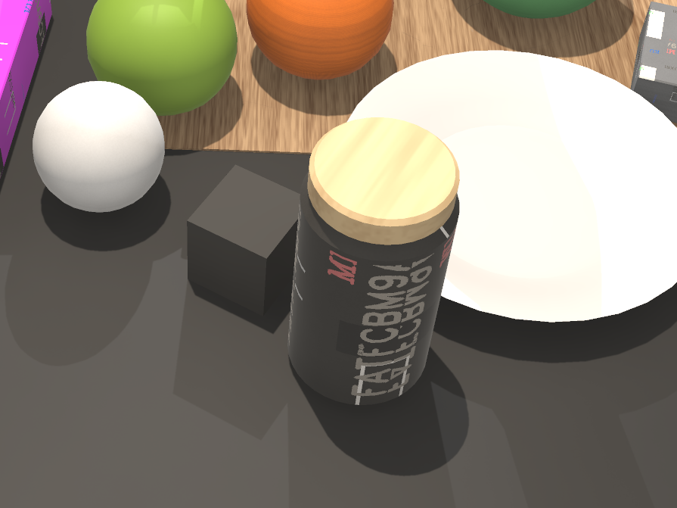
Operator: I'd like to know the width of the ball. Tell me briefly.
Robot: I'd put it at 2.6 inches.
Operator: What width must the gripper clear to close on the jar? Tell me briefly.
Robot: Approximately 2.5 inches.
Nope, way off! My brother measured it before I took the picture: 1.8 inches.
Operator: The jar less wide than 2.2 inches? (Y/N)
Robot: Y.
